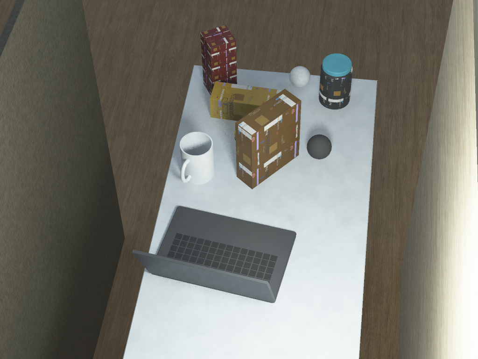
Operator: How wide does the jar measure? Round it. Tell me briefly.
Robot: About 9 centimetres across.
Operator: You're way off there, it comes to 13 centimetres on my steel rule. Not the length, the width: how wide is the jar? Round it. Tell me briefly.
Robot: 13 centimetres
